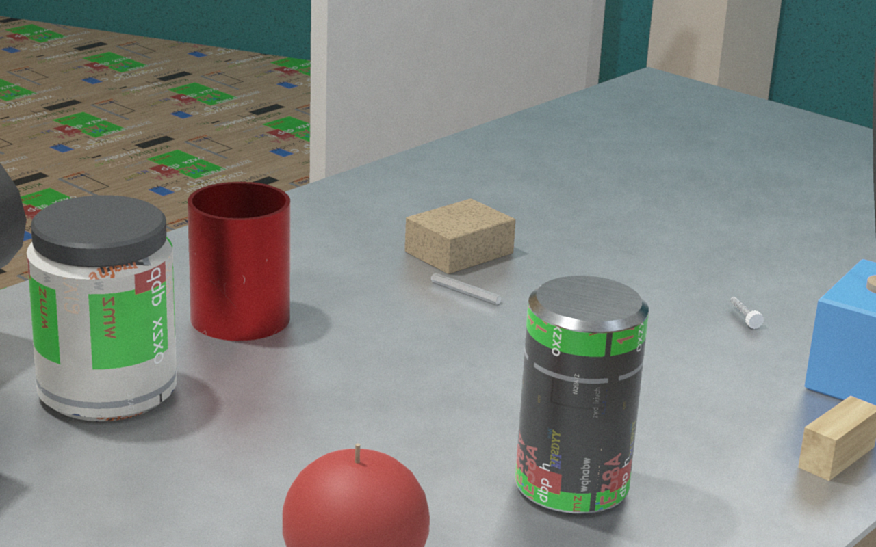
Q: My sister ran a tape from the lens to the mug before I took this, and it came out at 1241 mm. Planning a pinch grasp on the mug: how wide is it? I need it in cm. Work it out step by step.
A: Distance = 124.1 cm (your figure)
Edges: (189, 261), (289, 261)
Size in the image = 289 - 189 = 100 px
Focal length ≈ 1580 px
Actual size = distance · size in the image / focal length = 124.1 · 100 / 1580 = 7.9 cm
